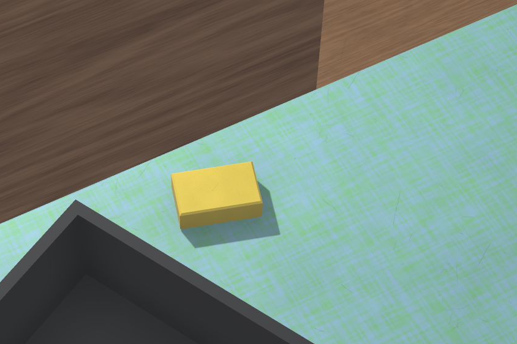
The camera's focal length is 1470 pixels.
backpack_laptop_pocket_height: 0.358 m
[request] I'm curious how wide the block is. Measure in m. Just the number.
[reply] 0.039
